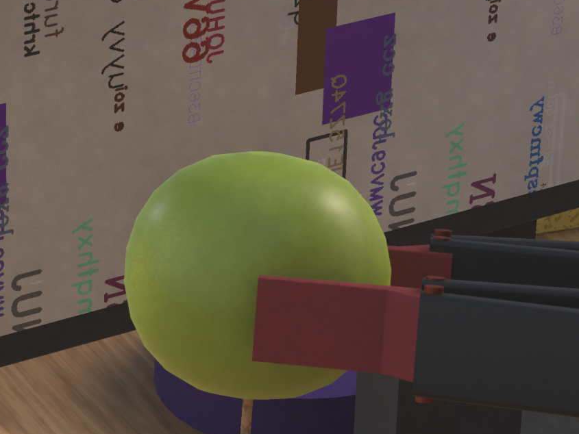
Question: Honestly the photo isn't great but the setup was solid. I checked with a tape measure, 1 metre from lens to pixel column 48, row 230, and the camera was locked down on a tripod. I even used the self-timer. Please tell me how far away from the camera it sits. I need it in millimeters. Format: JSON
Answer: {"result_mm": 1000}

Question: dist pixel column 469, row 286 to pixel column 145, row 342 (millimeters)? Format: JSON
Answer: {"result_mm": 84}

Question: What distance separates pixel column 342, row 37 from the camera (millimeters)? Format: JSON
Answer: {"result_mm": 1034}

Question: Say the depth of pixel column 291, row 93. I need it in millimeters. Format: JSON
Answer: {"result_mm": 1031}

